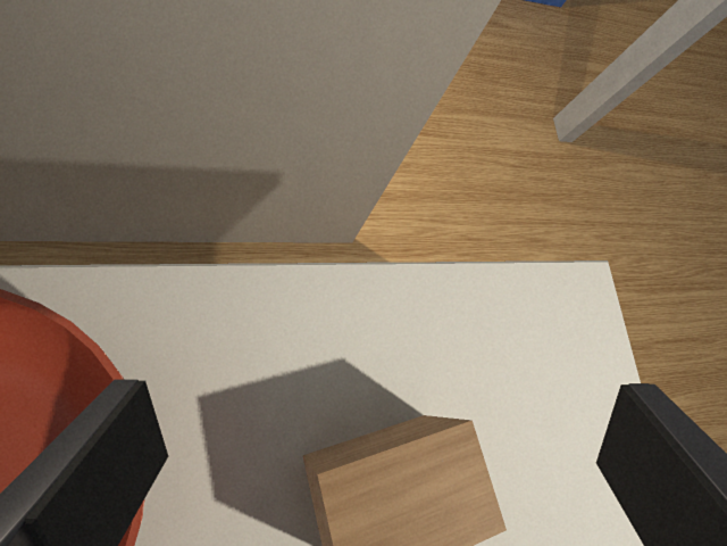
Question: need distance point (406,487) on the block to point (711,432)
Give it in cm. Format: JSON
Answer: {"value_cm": 161.6}

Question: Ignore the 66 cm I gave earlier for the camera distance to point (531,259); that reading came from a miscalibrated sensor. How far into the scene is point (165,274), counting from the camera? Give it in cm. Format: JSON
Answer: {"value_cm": 22.5}

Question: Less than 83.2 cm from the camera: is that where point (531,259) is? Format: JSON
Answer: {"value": false}

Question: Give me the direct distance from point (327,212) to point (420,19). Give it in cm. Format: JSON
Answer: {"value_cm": 52.6}

